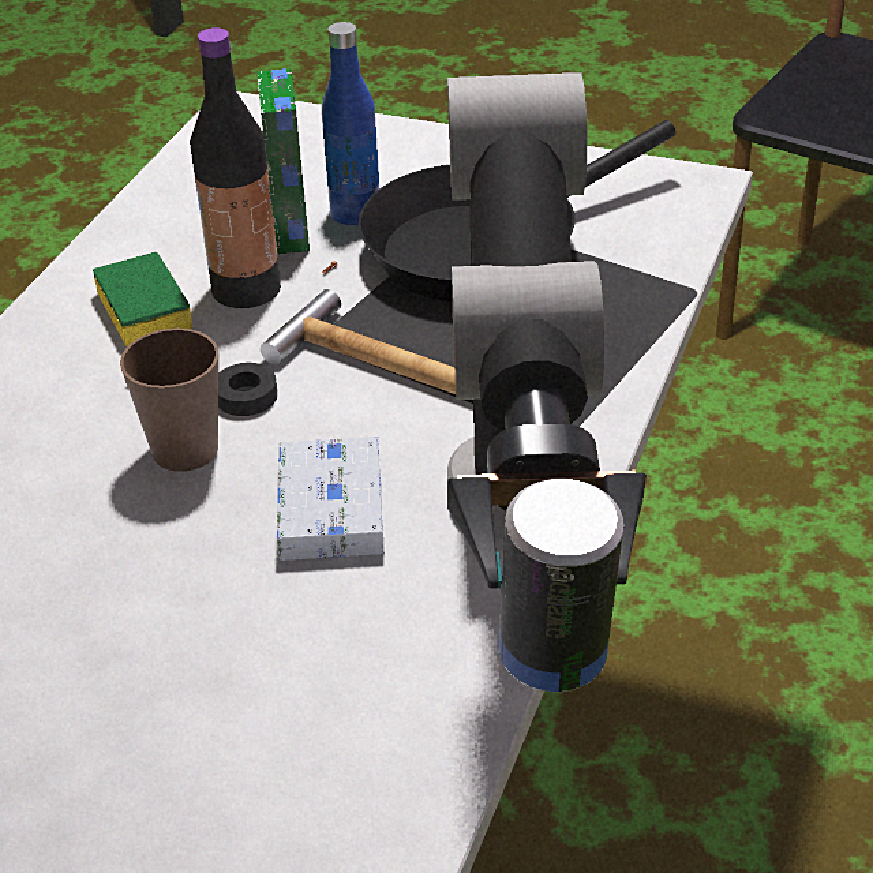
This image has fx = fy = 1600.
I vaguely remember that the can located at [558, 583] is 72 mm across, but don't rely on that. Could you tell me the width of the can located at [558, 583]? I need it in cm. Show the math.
Distance from the camera ≈ 90.0 cm
Endpoints: (503, 582), (615, 588)
Size in the image = √((615 − 503)² + (588 − 582)²) = 112 px
Real size = distance from the camera × size in the image ÷ focal length = 90.0 × 112 ÷ 1600 = 6.3 cm
